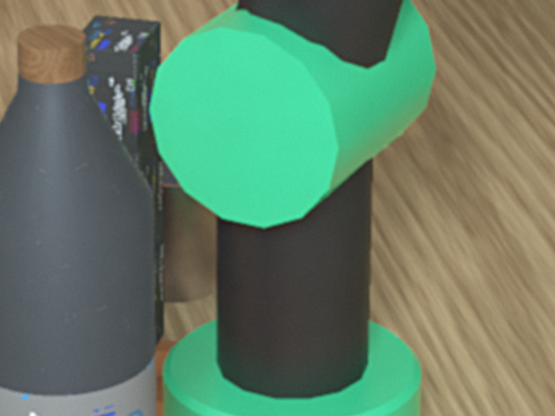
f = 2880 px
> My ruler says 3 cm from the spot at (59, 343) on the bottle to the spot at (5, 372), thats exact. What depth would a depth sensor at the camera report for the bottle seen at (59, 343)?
122 cm
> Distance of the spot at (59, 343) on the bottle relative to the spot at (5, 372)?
3 cm
